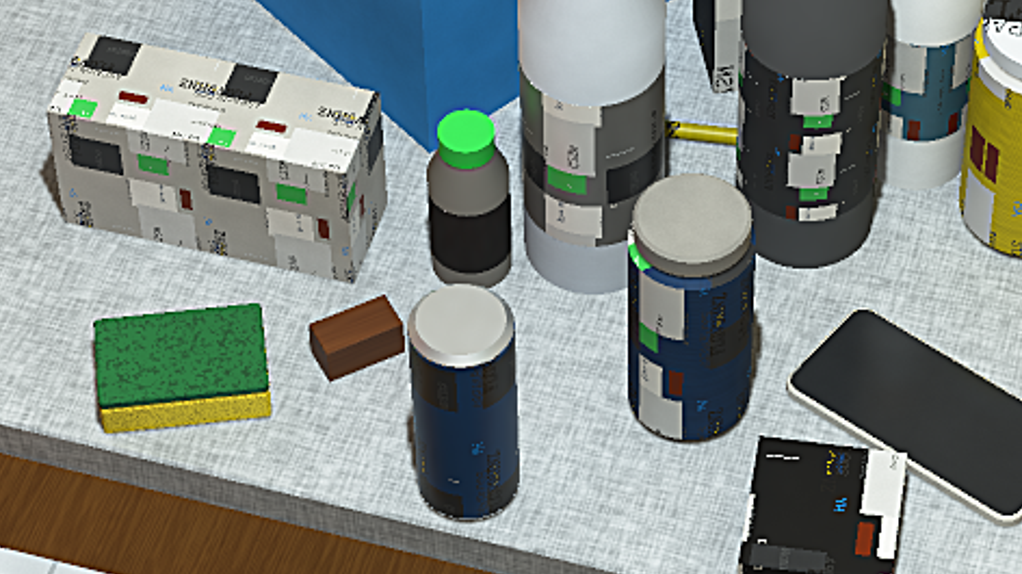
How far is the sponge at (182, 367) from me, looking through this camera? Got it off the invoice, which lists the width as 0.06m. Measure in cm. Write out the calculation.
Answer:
Actual size ≈ 6.0 cm (given)
Edges: (175, 313), (187, 423)
Size in pixels = √((187 - 175)² + (423 - 313)²) = 111 px
Focal length ≈ 3860 px
Depth = focal length × actual size / size in pixels = 3860 × 6.0 / 111 = 208.6 cm
